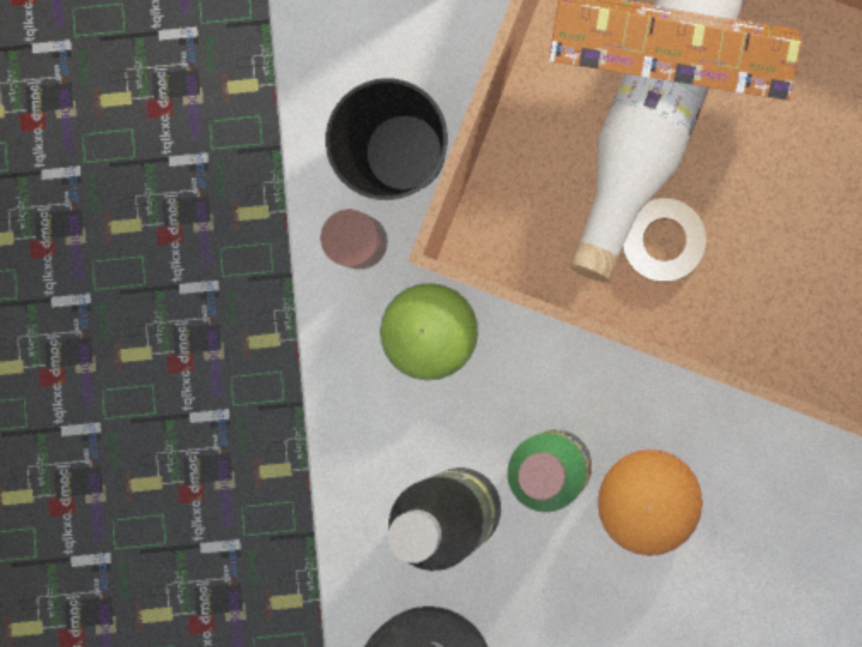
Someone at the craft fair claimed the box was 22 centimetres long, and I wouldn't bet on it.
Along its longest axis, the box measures 17 centimetres.
